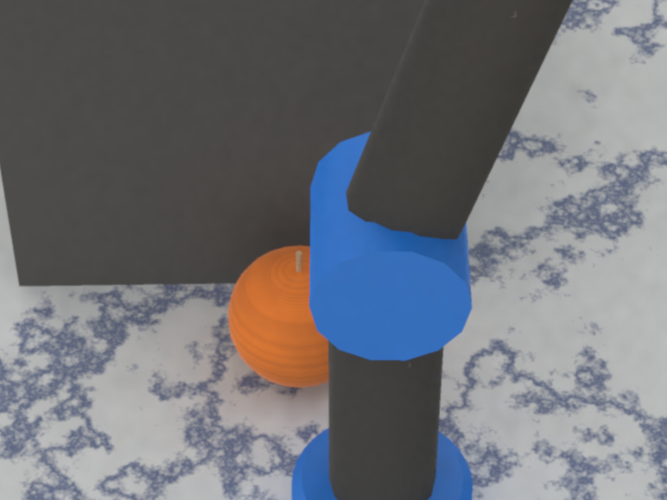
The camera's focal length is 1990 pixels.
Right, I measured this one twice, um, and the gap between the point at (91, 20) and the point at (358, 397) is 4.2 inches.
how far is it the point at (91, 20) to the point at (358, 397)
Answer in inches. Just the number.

4.2

